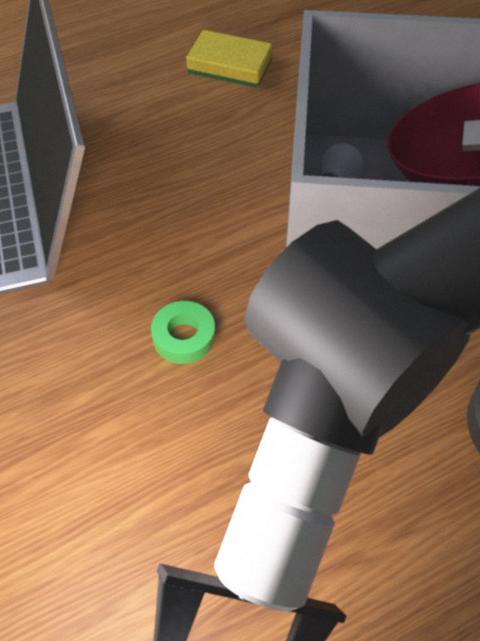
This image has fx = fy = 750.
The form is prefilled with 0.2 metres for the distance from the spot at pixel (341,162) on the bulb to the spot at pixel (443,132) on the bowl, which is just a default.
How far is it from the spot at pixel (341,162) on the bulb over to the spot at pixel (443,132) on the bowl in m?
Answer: 0.122
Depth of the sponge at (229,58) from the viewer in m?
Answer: 0.991
